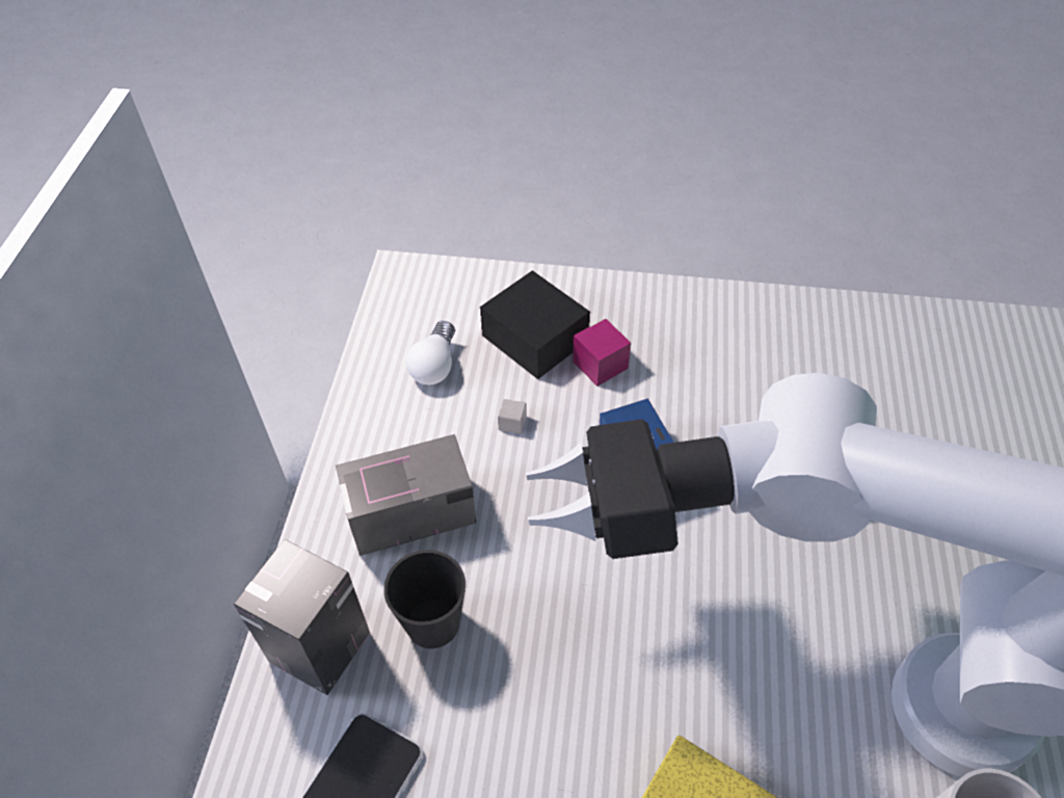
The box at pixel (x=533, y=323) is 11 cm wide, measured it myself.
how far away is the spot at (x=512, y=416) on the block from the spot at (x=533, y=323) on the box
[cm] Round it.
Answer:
The Euclidean distance from the spot at (x=533, y=323) on the box to the spot at (x=512, y=416) on the block measures 12 cm.
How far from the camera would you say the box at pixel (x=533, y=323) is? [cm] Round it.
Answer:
The box at pixel (x=533, y=323) is at a depth of 104 cm.
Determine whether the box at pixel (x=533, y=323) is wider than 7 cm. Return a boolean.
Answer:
true
